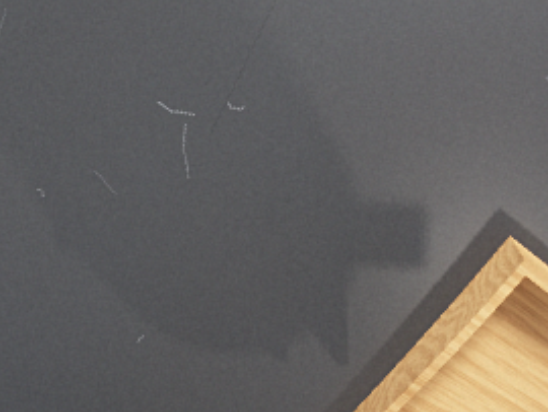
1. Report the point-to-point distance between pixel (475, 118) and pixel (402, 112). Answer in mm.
approximately 21 millimetres
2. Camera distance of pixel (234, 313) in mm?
approximately 162 millimetres
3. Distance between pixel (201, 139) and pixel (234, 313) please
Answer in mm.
approximately 60 millimetres
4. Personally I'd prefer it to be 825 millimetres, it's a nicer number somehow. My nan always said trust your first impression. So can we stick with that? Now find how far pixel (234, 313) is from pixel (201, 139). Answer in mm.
approximately 60 millimetres
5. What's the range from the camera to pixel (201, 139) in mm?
approximately 147 millimetres
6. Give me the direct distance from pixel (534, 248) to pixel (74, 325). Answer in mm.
approximately 177 millimetres
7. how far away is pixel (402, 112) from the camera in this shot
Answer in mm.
approximately 130 millimetres
